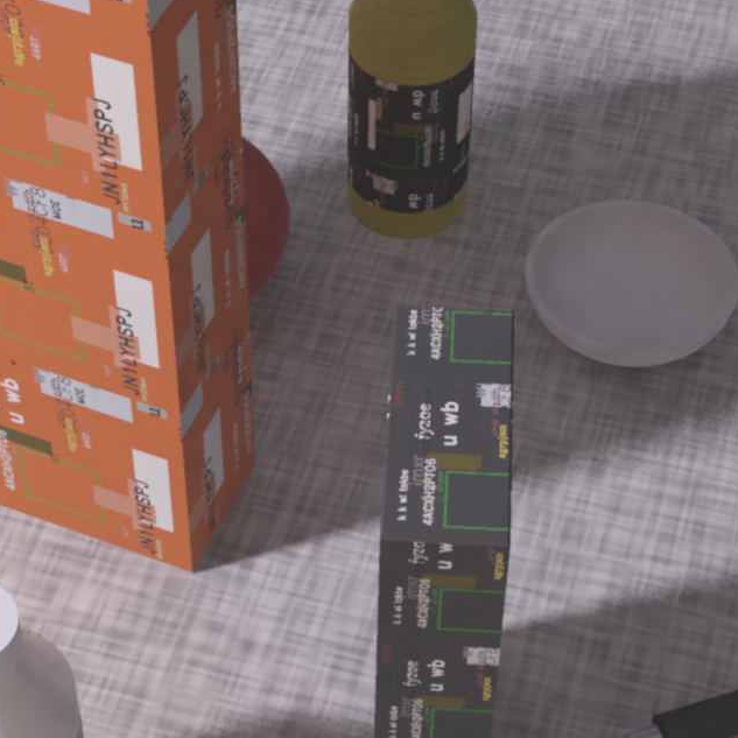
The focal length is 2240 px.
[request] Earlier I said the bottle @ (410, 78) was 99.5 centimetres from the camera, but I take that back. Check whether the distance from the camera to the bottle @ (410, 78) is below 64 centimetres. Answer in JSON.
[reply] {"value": false}
